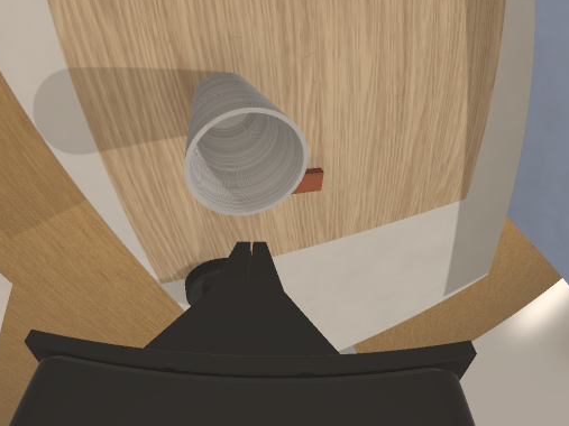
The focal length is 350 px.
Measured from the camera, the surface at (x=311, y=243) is 16.6 inches away.
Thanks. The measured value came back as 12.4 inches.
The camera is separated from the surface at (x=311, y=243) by 12.4 inches.
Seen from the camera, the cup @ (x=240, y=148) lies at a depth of 7.9 inches.
